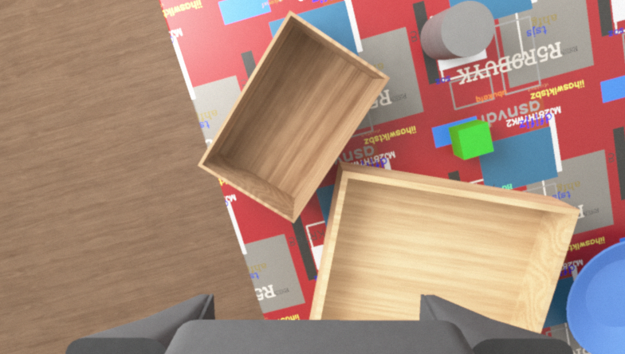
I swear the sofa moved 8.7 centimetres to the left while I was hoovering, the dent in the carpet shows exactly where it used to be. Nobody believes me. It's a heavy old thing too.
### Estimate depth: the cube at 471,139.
46.8 centimetres

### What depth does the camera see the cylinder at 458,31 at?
40.3 centimetres

